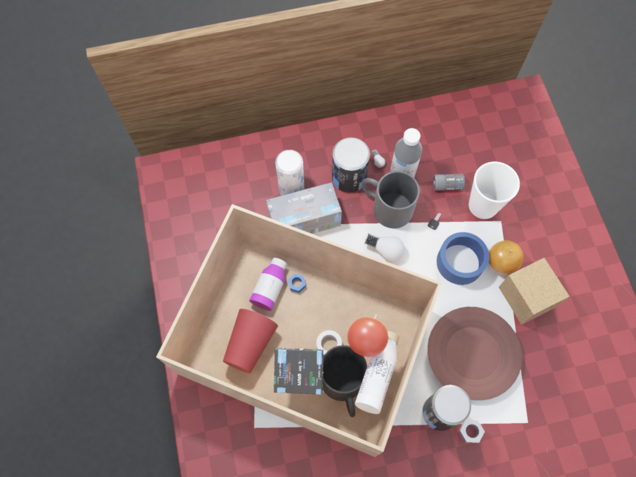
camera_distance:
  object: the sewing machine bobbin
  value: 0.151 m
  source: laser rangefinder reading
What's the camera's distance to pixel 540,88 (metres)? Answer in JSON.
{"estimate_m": 1.448}
